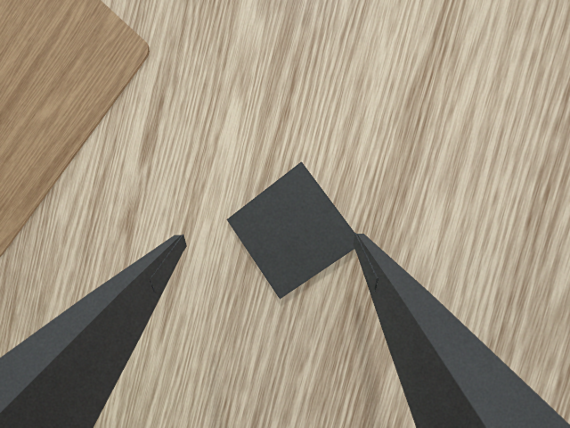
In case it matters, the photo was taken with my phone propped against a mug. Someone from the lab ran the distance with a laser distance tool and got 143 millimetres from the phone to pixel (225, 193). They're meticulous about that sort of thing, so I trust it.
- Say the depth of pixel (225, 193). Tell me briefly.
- The z-distance from the camera to pixel (225, 193) is 143 millimetres.
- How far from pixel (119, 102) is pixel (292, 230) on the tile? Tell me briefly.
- The 3D distance between pixel (292, 230) on the tile and pixel (119, 102) comes to 153 millimetres.
